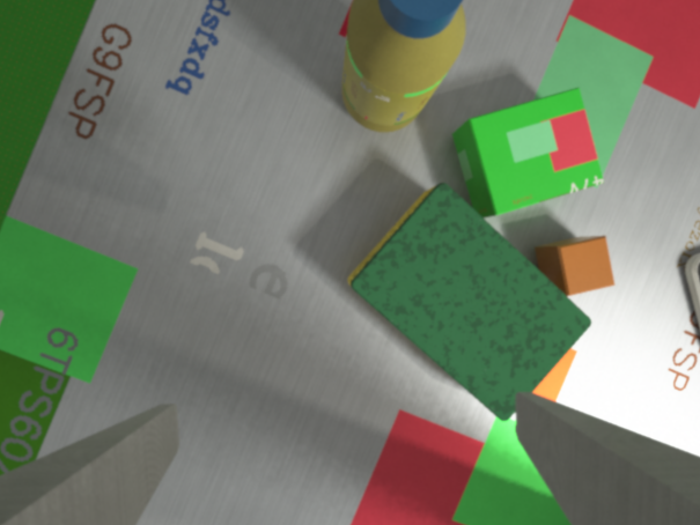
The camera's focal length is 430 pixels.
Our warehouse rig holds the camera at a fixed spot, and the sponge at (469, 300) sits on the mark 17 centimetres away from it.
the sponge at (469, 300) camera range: 17 centimetres.
